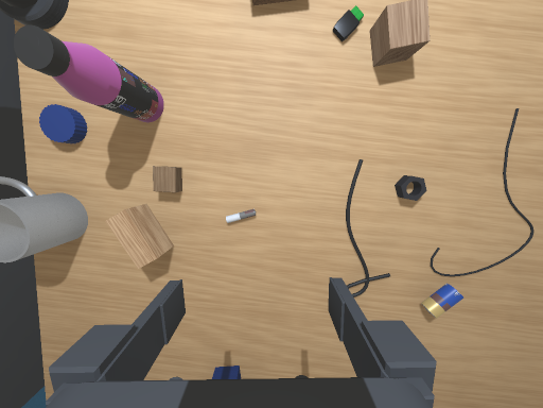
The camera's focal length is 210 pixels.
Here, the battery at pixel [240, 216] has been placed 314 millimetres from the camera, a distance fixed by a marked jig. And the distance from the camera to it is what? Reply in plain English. 314 millimetres, going by the figure you gave.
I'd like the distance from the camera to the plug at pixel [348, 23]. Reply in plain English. The depth is 271 millimetres.
